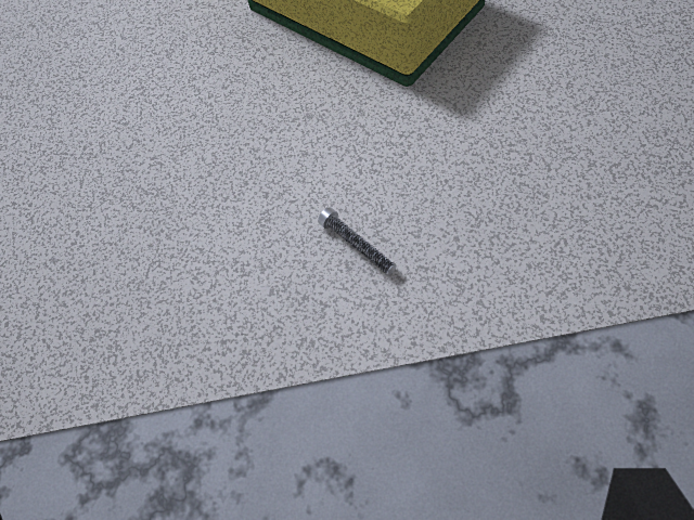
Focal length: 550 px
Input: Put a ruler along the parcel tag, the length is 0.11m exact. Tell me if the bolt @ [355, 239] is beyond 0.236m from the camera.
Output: no
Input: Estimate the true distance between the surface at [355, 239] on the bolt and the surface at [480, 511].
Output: approximately 0.097m
